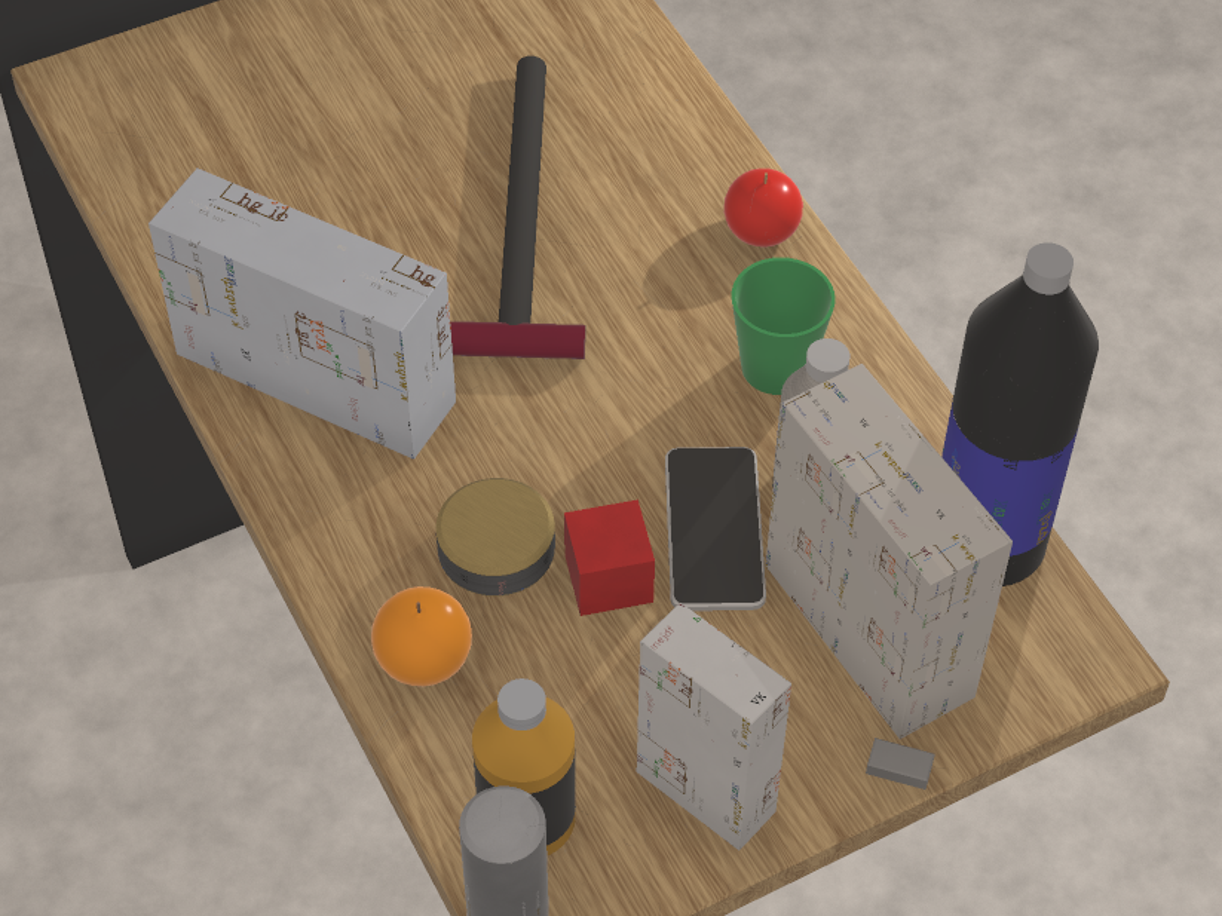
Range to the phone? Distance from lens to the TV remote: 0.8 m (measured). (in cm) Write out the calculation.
True size ~ 6.7 cm
Endpoints: (669, 530), (761, 527)
Apparent size = sqrt((761 - 669)**2 + (530 - 527)**2) = 92 px
Focal length ~ 2450 px
Depth = focal length * true size / apparent size = 2450 * 6.7 / 92 = 178.4 cm
